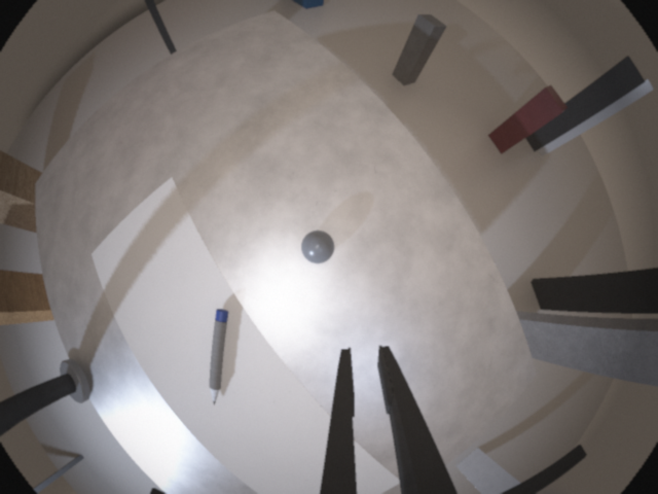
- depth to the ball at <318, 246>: 26.1 cm.
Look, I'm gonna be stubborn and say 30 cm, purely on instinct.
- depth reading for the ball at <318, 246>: 26.1 cm.
